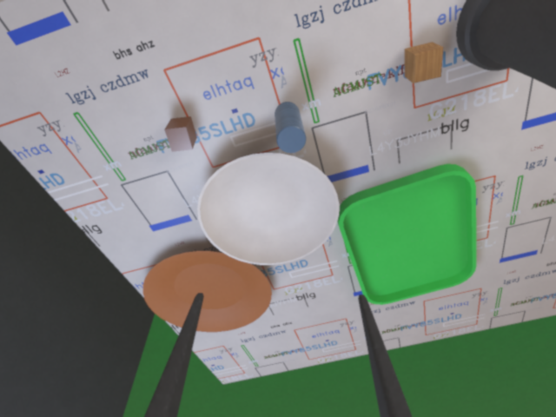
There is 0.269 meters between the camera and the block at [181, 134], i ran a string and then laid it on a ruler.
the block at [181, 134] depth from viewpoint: 0.269 meters.
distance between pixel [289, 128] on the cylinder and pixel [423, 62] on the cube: 0.115 meters.
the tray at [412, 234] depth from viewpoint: 0.375 meters.
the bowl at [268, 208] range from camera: 0.344 meters.
